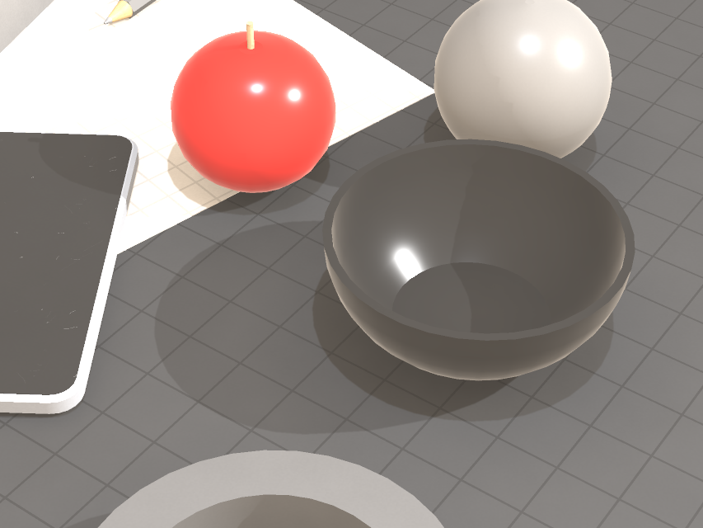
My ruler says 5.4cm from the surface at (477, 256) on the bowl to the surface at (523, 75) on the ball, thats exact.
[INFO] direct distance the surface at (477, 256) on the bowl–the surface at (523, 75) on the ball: 5.4cm
